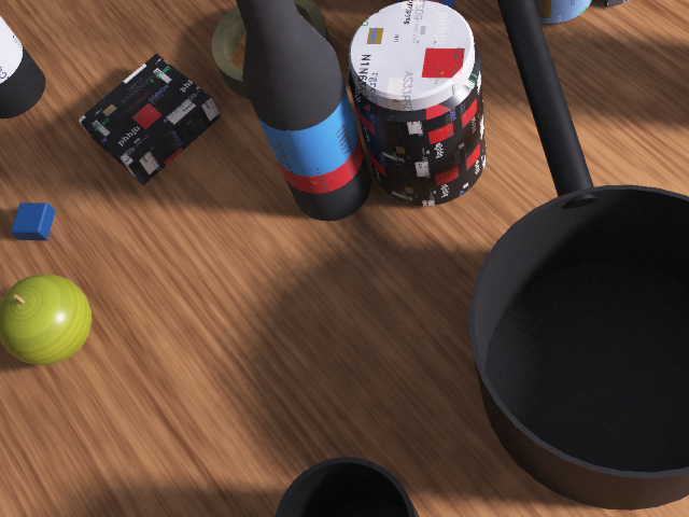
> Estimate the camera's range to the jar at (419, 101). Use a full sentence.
The distance from the camera to the jar at (419, 101) is 52 cm.
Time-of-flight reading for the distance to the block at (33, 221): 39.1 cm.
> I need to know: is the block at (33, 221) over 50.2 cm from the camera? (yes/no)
no
